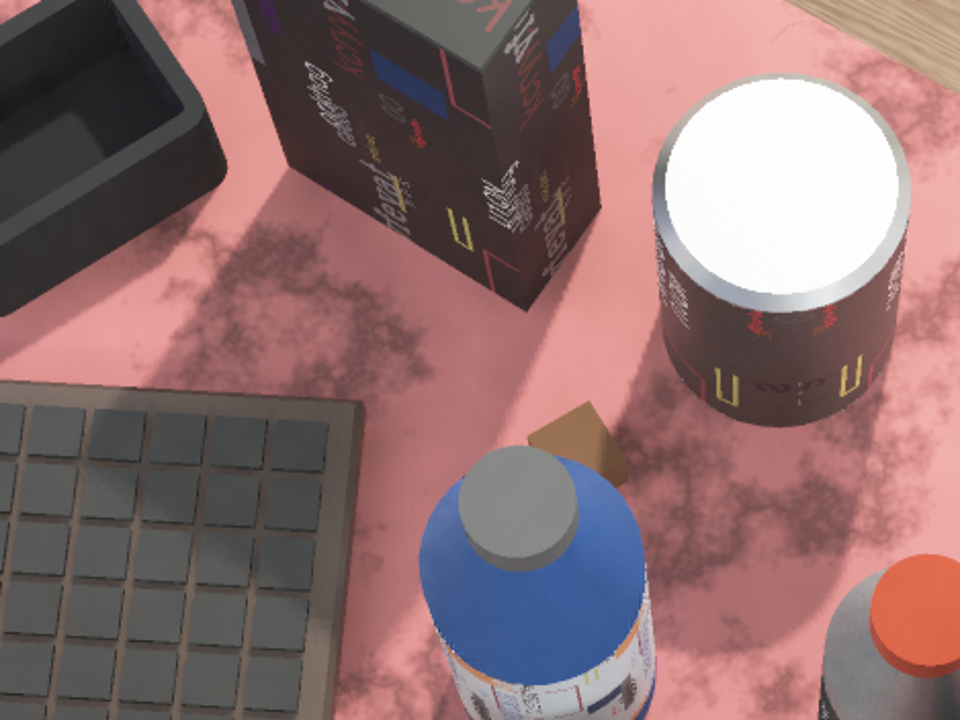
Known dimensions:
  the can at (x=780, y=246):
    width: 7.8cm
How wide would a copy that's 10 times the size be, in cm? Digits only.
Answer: 78
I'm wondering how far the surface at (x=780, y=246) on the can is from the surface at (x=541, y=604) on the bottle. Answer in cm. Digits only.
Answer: 15
